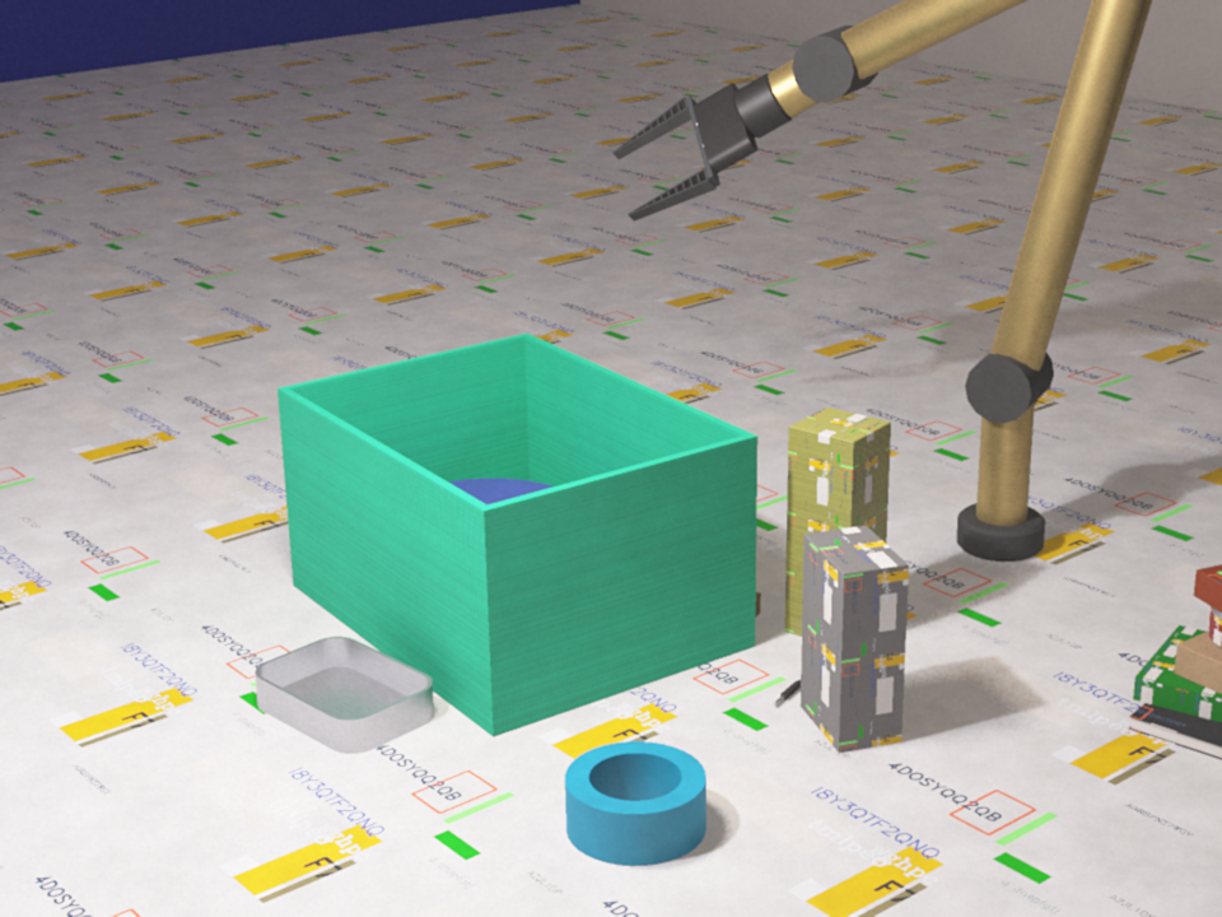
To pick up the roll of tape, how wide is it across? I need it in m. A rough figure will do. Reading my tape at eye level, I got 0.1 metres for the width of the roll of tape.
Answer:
0.1 metres
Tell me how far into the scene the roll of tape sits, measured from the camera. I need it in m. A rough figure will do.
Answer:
approximately 1.4 metres
